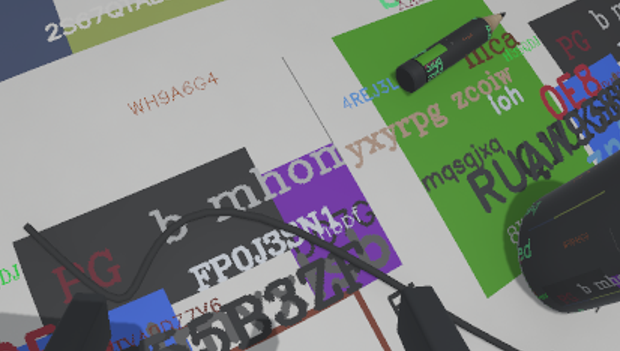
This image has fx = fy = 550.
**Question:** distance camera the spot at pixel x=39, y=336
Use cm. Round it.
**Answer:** 21 centimetres

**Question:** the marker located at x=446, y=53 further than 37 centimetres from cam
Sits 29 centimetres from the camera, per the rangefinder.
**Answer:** no

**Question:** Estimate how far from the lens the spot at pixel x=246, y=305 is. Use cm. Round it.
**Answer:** 24 centimetres

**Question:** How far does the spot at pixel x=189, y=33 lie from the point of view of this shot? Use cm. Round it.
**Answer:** 28 centimetres

